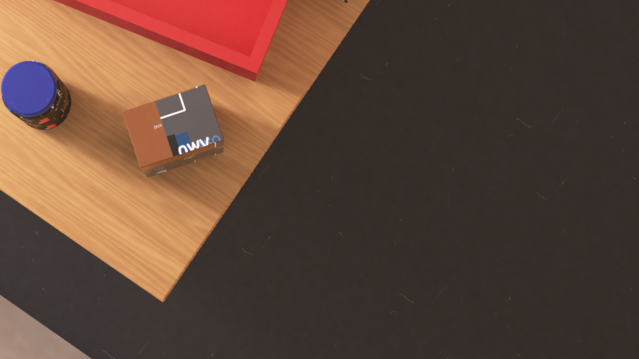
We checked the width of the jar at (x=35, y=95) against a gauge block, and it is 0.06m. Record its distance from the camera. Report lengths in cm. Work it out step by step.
Real size = 6.0 cm (your figure)
Edge pixels: (15, 115), (56, 74)
Size in pixels = sqrt((56 - 15)^2 + (115 - 74)^2) = 58 px
Focal length ≈ 1460 px
Depth = focal length * real size / size in pixels = 1460 * 6.0 / 58 = 151.0 cm
